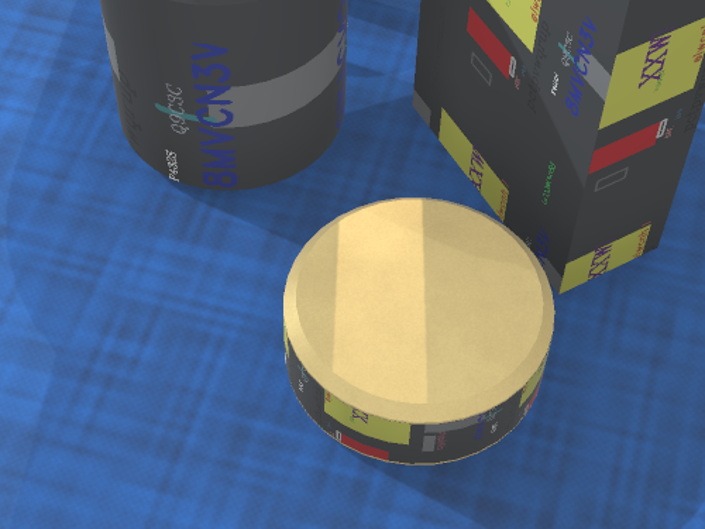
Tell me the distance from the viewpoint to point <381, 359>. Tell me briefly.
Somewhere near 44.1 cm.
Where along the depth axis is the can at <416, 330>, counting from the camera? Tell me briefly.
Around 44.7 cm.
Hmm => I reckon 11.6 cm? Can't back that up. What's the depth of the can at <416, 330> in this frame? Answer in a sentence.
It's about 44.7 cm away.
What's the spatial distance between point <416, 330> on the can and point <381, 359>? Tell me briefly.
Approximately 1.5 cm.
